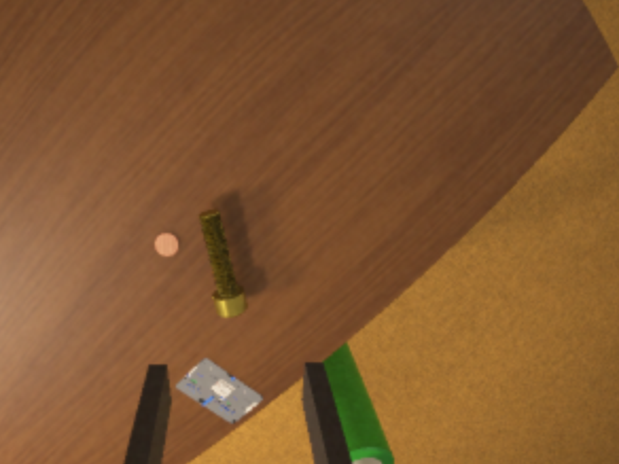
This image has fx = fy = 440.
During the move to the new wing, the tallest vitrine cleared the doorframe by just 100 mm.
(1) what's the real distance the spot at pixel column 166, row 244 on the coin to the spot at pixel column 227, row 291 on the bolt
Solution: 72 mm
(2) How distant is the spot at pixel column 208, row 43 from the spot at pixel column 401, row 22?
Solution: 174 mm
